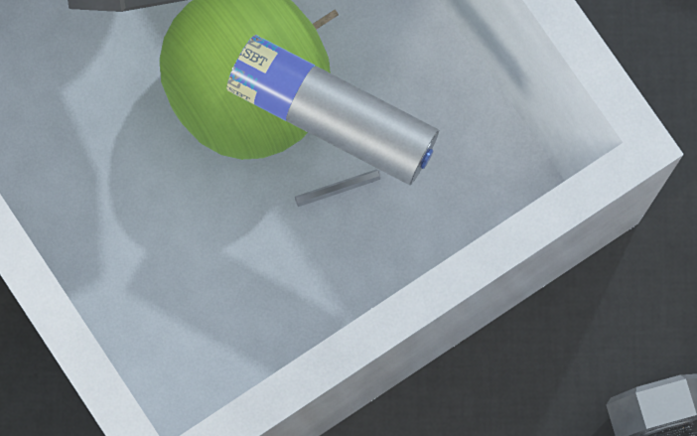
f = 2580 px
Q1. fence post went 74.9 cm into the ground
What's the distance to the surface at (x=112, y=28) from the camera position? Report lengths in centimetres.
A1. Around 94.4 cm

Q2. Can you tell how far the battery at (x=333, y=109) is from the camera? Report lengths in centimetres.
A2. Around 85.4 cm

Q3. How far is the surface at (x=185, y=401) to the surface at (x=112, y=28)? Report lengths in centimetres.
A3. Around 14 cm

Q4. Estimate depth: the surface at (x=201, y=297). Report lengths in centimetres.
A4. Around 92.6 cm

